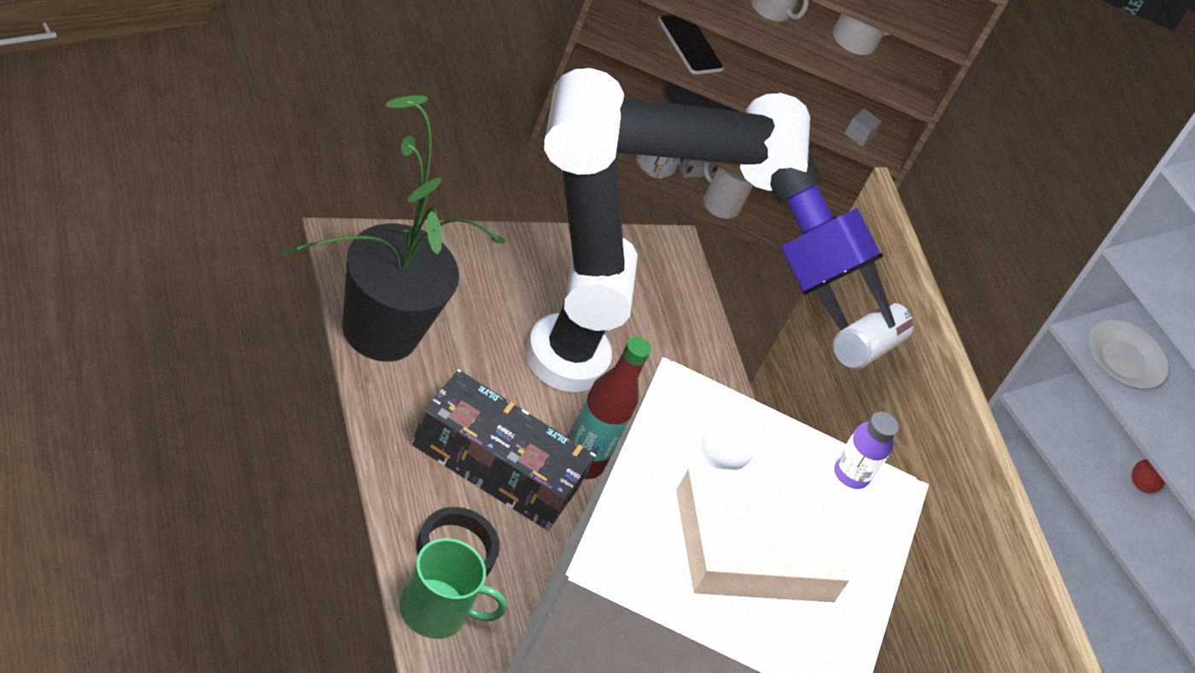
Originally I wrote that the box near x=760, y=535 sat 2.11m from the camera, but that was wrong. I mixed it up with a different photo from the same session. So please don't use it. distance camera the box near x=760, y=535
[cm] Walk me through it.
True size ~ 15.9 cm
Edge pixels: (682, 529), (840, 540)
Size in pixels = sqrt((840 - 682)**2 + (540 - 529)**2) = 158 px
Focal length ~ 2150 px
Depth = focal length * true size / size in pixels = 2150 * 15.9 / 158 = 216.4 cm
